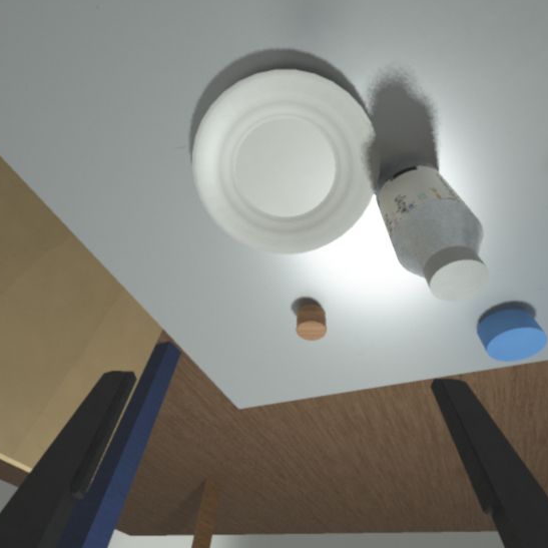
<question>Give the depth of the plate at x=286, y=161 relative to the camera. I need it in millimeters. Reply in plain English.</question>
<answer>The camera is 259 mm from the plate at x=286, y=161.</answer>
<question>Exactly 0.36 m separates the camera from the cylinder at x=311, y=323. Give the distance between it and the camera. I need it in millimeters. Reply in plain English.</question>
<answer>I'll go with the given 360 mm.</answer>
